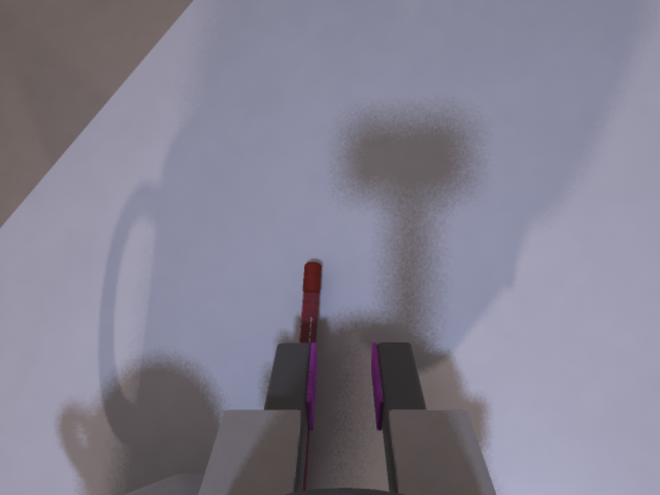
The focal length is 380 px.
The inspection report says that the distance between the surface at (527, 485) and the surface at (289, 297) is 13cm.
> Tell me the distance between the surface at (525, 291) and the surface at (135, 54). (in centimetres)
165cm
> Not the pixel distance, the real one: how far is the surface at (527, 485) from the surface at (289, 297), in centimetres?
13cm
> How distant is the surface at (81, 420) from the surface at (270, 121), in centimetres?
21cm
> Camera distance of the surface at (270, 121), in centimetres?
24cm
